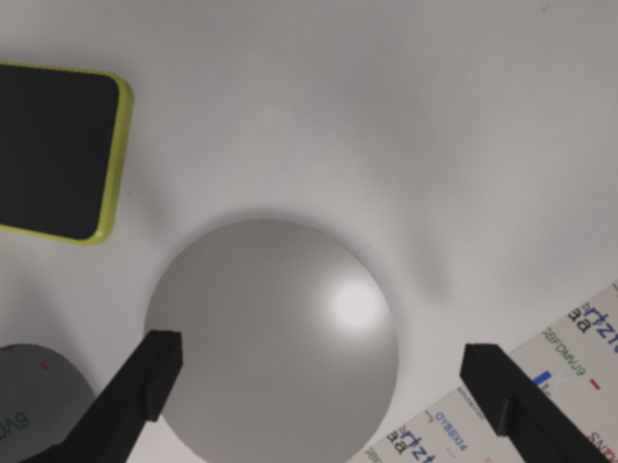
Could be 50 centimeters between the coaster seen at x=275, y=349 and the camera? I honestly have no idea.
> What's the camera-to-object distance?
Its depth is about 14 centimeters.
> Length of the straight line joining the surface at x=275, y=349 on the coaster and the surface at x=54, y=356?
Straight line: 9 centimeters.
